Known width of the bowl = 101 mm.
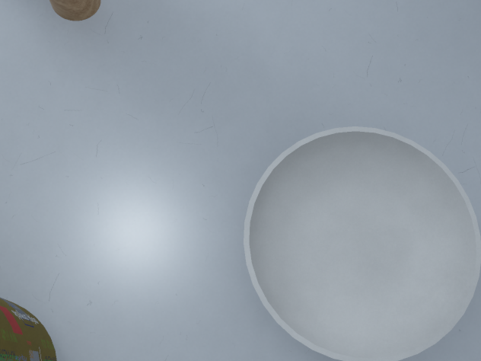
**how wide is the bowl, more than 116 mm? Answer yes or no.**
no

